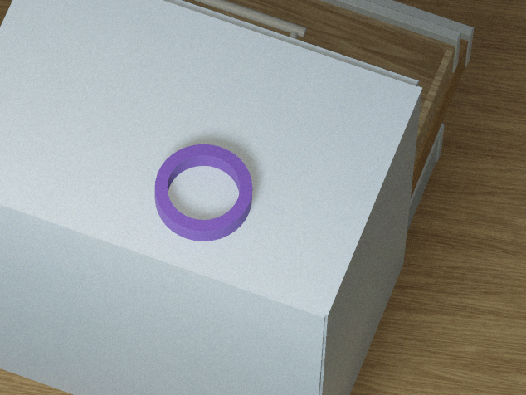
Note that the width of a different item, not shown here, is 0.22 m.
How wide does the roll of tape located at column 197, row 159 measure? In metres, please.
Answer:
0.1
